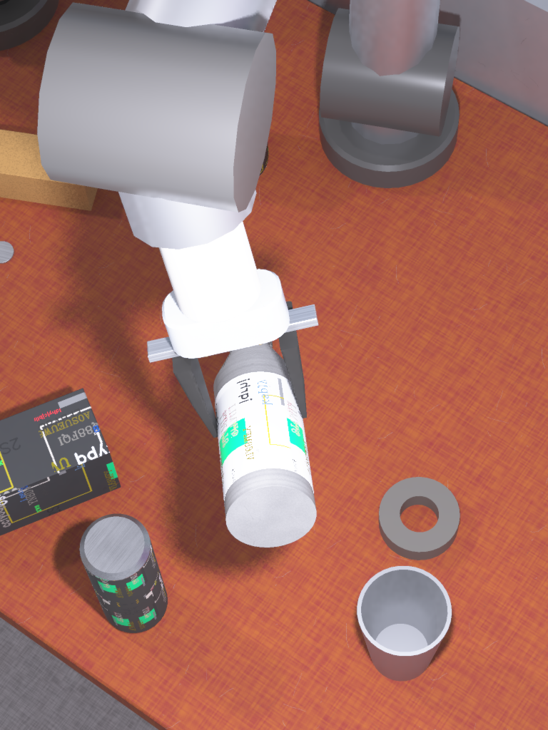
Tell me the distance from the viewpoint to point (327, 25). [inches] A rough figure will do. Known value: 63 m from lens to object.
It looks closer to 63 in, so I'd double-check that 63 m.
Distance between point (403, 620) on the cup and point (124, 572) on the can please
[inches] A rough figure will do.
10 in.
